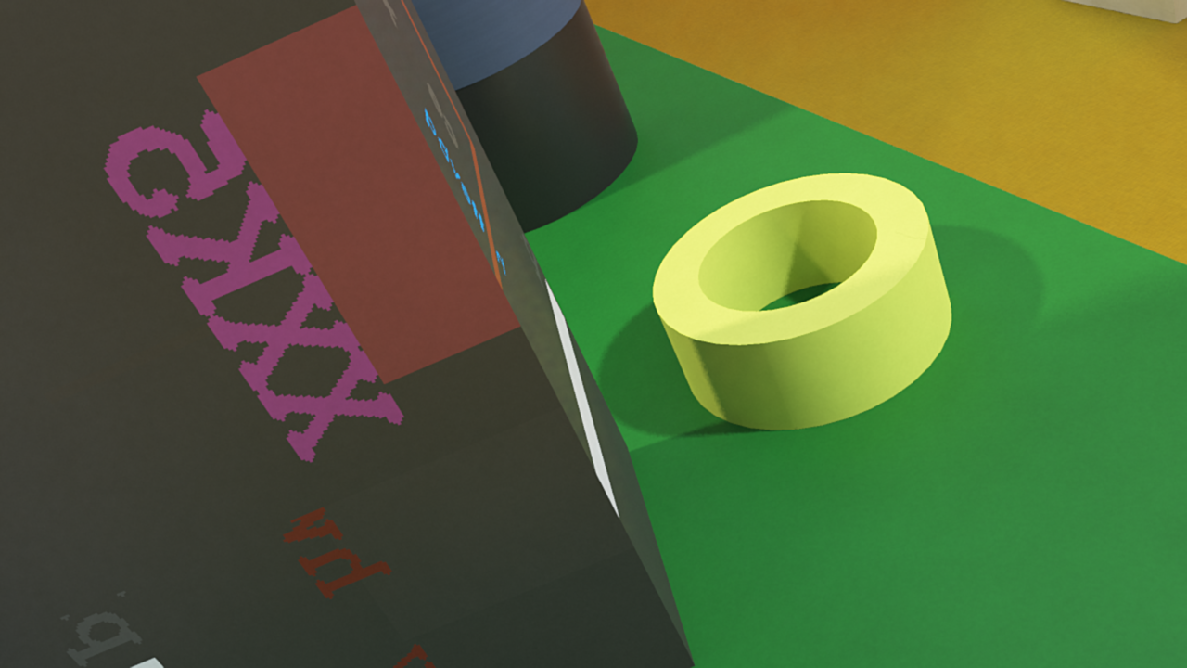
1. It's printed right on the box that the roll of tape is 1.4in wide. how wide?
1.4in
